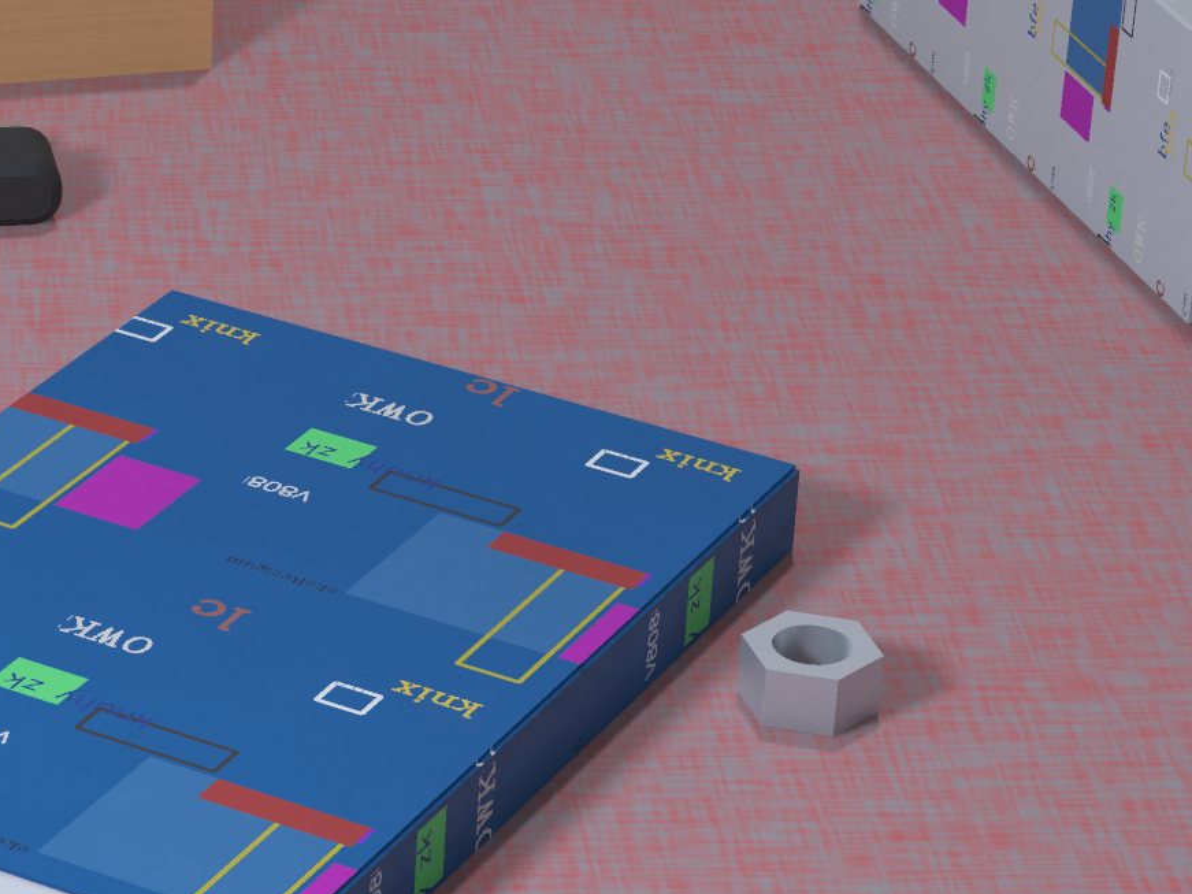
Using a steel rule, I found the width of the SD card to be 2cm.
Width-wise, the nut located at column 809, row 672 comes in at 2.9cm.
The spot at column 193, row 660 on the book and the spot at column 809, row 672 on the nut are 12.6cm apart.
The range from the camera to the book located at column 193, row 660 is 107cm.
